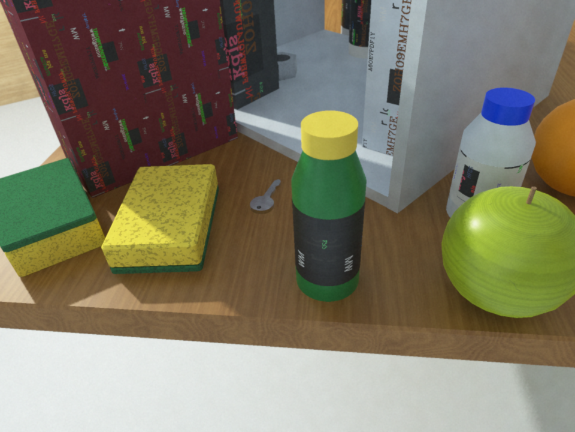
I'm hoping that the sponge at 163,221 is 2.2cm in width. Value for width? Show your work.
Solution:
Depth ≈ 33.5 cm
Endpoints: (113, 220), (213, 217)
Size in the image = √((213 - 113)² + (220 - 217)²) = 100 px
Focal length ≈ 440 px
Physical size = depth × size in the image / focal length = 33.5 × 100 / 440 = 7.6 cm
